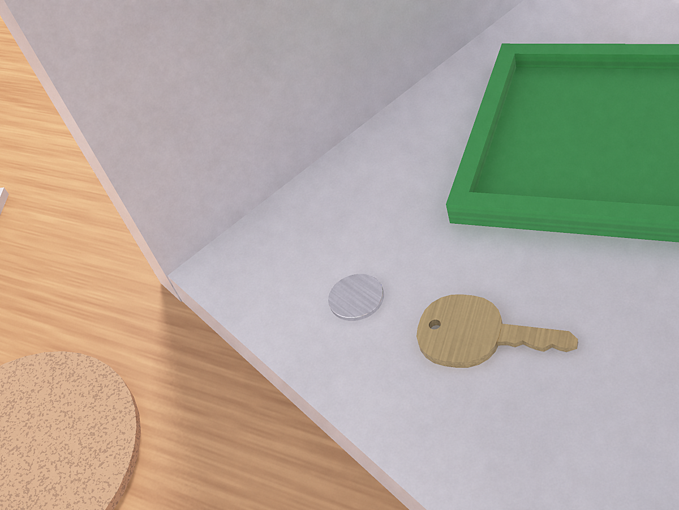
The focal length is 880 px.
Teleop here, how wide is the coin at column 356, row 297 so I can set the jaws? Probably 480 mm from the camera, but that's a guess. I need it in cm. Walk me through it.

Distance from the camera ≈ 30.9 cm
Opposite edges: (330, 307), (382, 286)
Apparent span = √((382 − 330)² + (307 − 286)²) = 56 px
Real span = distance from the camera × apparent span / focal length = 30.9 × 56 / 880 = 2.0 cm
